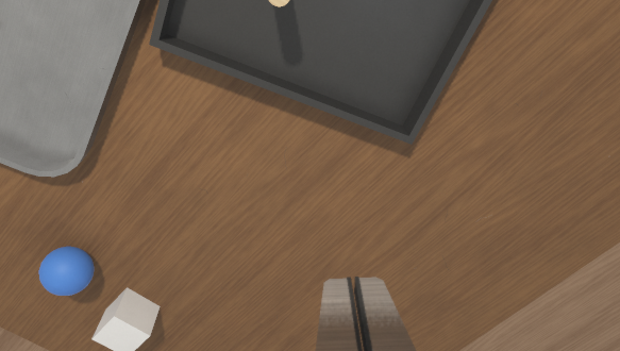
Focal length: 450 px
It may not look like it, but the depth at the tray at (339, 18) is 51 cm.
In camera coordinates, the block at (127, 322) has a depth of 63 cm.
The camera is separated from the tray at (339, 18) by 51 cm.
